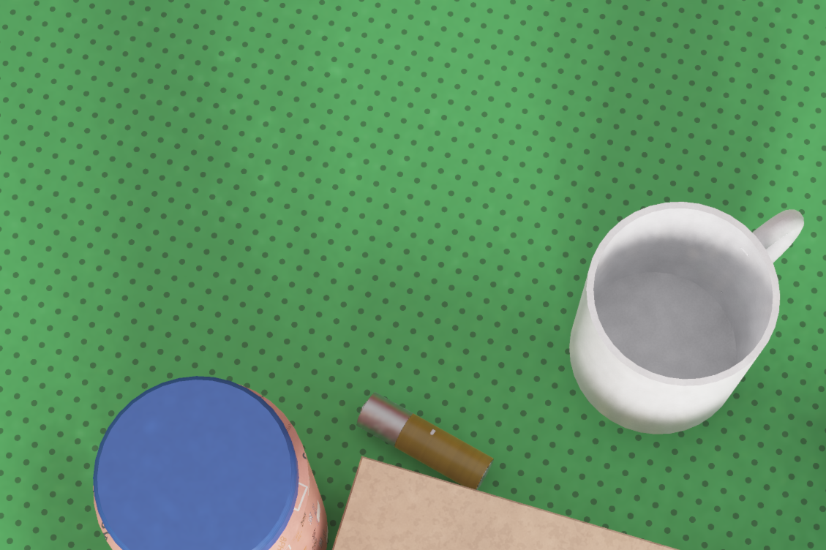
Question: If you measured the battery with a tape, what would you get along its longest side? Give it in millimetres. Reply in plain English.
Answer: Along its longest axis, the battery measures 66 mm.

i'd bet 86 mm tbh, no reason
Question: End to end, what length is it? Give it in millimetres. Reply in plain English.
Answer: Along its longest axis, the battery measures 66 mm.

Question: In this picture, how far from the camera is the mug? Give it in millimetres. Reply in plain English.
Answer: Seen from the camera, the mug lies at a depth of 812 mm.

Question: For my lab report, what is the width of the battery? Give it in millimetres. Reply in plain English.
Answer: The physical width of the battery comes out to 17 mm.

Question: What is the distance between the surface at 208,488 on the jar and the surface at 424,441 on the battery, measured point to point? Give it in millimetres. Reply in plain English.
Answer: Straight-line distance, the surface at 208,488 on the jar to the surface at 424,441 on the battery: 163 mm.

